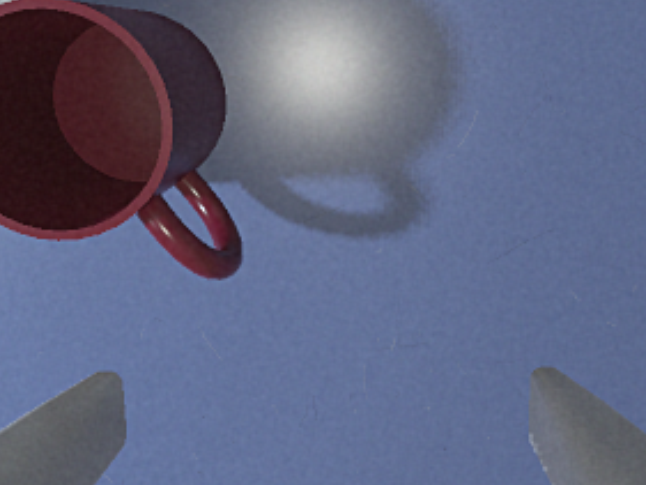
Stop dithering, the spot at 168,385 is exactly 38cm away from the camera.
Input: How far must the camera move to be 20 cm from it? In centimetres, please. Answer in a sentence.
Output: That comes to 18 cm.
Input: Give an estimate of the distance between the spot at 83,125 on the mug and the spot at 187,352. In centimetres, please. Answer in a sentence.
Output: I get 12.7 cm.
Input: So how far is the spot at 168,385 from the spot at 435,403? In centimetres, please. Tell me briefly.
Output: 14.1 cm
